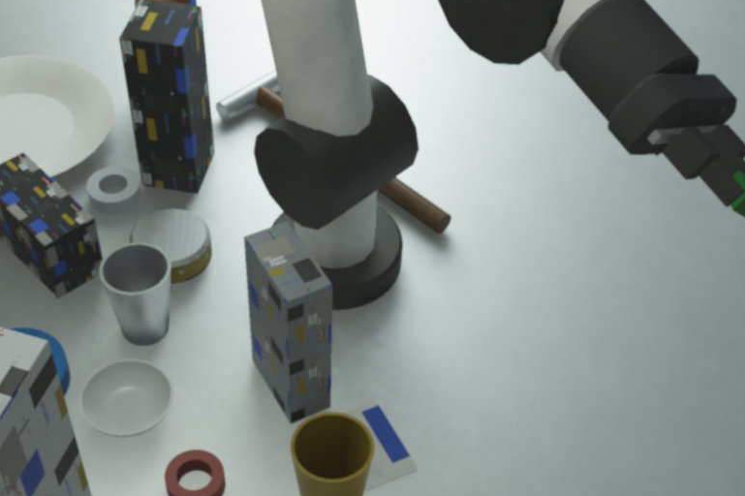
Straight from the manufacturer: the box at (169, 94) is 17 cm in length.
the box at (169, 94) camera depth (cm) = 95
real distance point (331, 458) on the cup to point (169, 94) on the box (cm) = 34
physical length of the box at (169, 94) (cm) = 17
